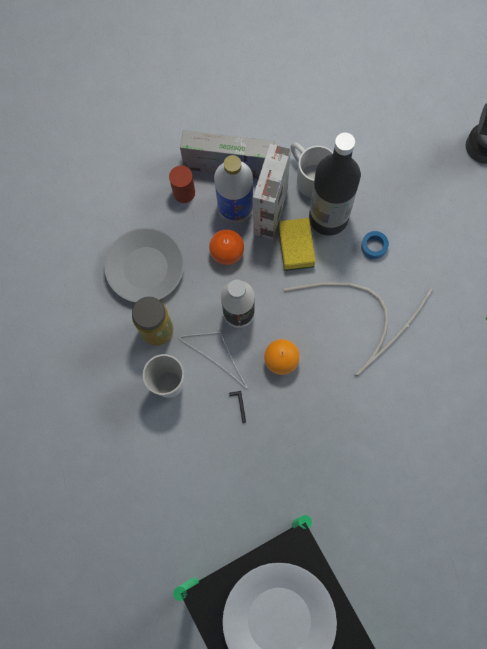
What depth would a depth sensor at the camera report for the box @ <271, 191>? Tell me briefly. 1.35 m, roughly.
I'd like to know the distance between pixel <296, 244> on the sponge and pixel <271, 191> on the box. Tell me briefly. Approximately 0.16 m.
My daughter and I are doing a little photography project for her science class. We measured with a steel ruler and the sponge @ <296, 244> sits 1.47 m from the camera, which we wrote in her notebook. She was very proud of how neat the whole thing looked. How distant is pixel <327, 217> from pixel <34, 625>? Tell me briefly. 0.86 m
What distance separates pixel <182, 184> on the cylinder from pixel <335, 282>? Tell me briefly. 0.33 m
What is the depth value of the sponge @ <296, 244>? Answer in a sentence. That's 1.47 m.
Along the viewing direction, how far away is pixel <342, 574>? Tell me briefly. Depth: 1.35 m.
